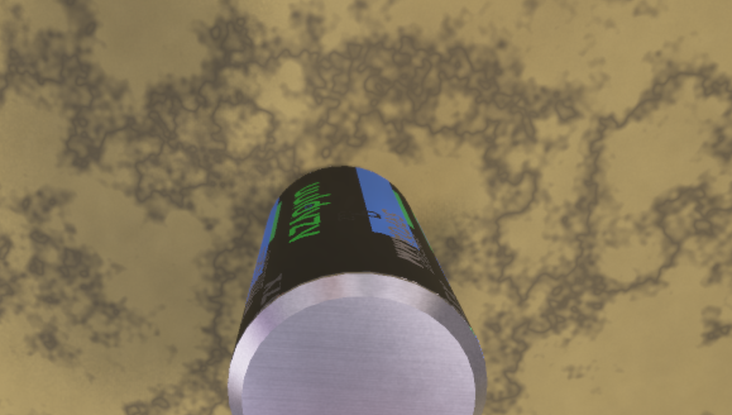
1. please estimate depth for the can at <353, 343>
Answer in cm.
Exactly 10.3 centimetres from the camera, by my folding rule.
10.3 centimetres
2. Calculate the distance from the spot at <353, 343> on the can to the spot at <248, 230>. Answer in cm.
approx. 9.4 centimetres
